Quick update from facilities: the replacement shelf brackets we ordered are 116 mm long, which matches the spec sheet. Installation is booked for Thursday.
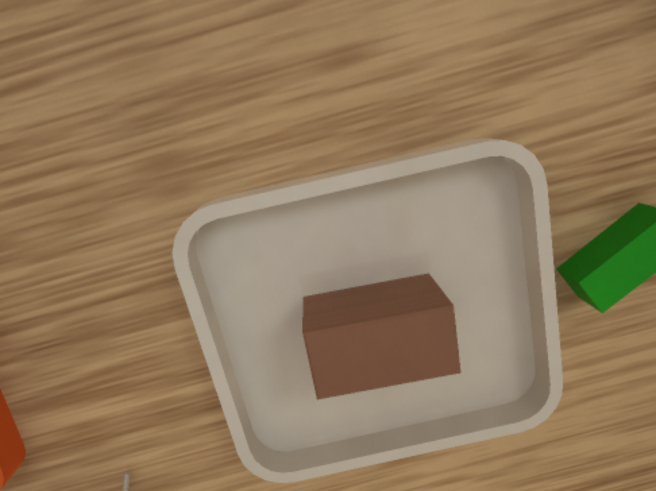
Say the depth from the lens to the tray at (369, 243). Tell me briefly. It's about 247 mm away.
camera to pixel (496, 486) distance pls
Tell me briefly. I'd estimate 292 mm.
